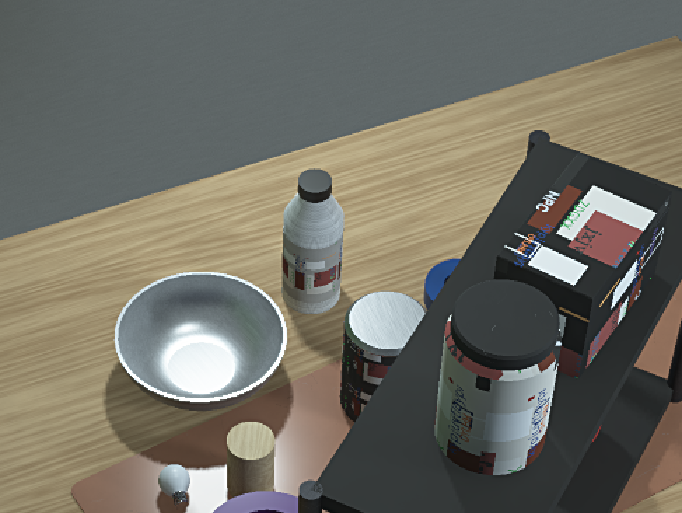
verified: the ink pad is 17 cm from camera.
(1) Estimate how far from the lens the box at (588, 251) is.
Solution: 162 cm.
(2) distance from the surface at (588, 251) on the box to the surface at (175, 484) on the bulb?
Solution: 44 cm.
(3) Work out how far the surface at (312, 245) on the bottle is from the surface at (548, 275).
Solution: 39 cm.
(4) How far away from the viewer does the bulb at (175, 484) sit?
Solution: 184 cm.
